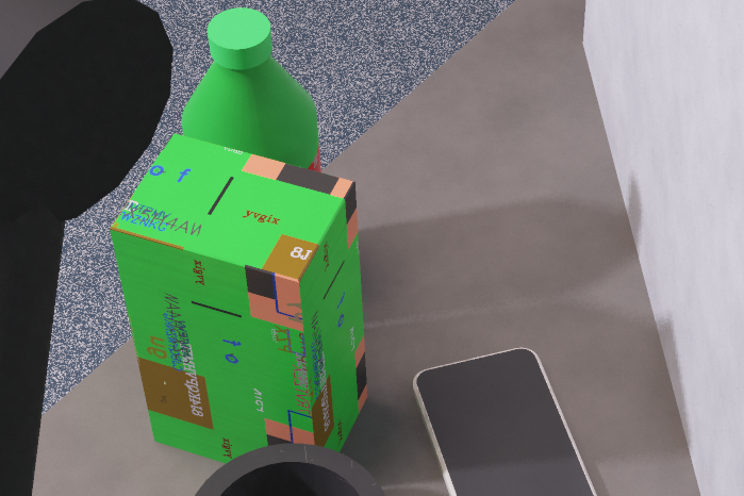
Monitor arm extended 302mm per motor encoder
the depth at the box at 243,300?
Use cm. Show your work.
Physical size: about 11.3 cm
Edges: (126, 302), (360, 289)
Apparent size = sqrt((360 - 126)^2 + (302 - 289)^2) = 234 px
Focal length: about 1780 px
Distance = focal length * physical size / apparent size = 1780 * 11.3 / 234 = 86.0 cm
